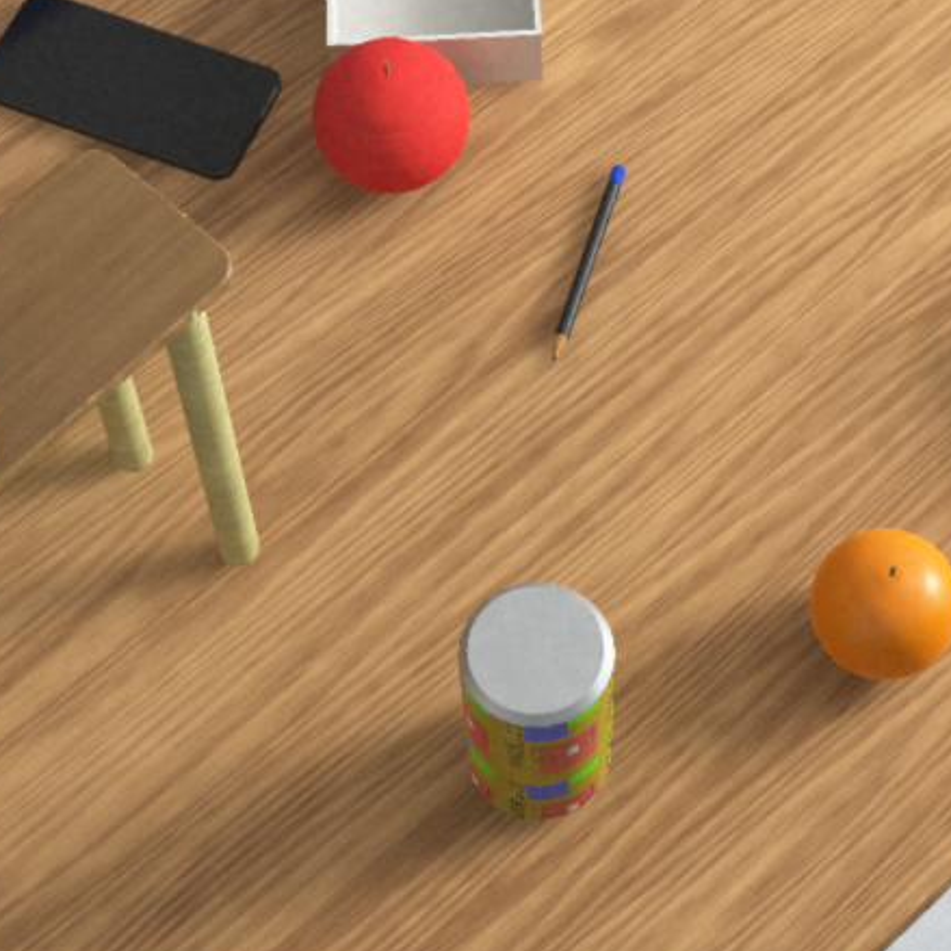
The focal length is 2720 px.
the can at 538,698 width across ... 62 mm
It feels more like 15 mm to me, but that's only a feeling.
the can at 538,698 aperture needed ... 62 mm
